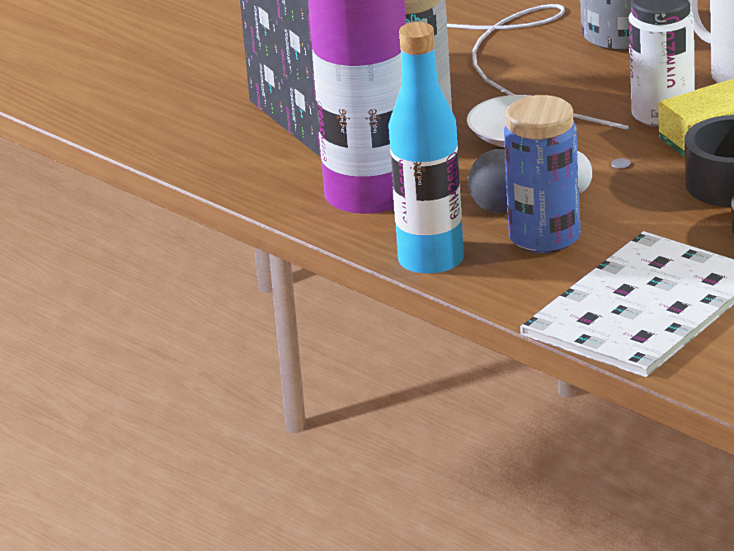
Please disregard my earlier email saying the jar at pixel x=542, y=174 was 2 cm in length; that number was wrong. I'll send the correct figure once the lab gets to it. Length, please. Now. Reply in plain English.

It comes to about 14 cm.

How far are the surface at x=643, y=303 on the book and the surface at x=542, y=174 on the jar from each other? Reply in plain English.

Just about 16 cm.

